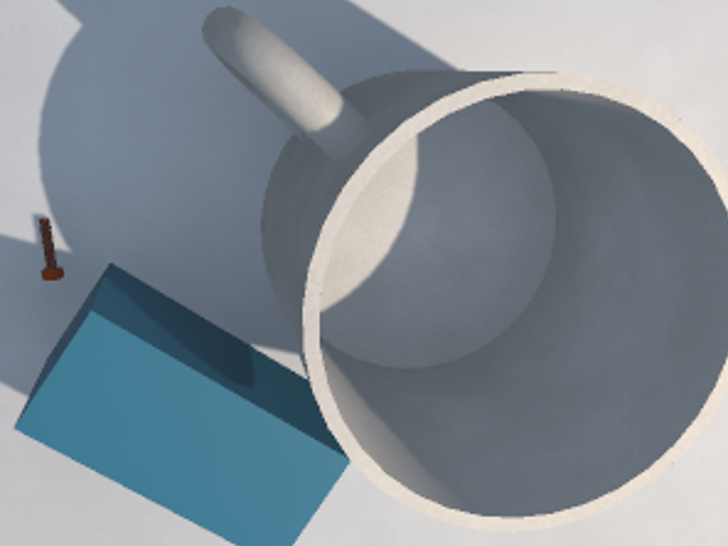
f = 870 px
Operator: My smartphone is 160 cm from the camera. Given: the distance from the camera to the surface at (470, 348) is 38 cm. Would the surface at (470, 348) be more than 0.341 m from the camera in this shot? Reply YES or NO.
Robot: YES
